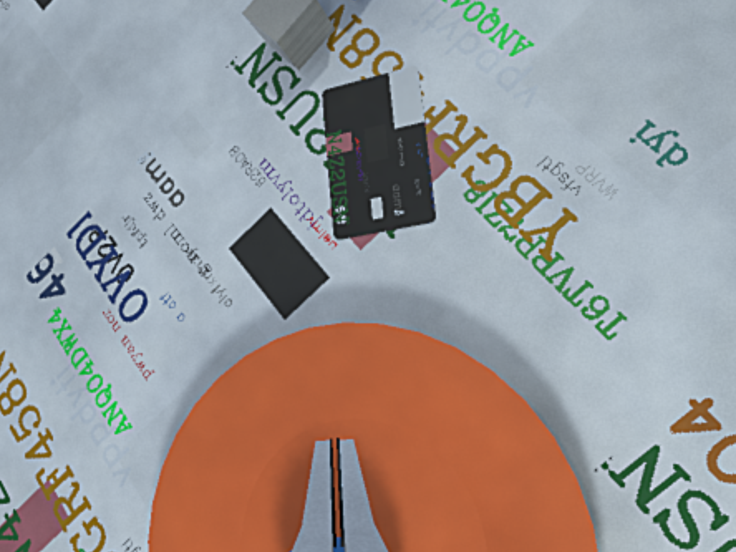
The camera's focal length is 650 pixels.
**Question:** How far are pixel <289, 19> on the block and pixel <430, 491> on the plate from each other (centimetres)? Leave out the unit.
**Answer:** 24.5

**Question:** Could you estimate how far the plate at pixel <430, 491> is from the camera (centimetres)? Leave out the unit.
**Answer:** 29.3

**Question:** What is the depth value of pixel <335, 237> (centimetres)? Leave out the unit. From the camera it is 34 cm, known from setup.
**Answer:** 34

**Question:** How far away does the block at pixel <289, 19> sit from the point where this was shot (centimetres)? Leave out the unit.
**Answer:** 34.1

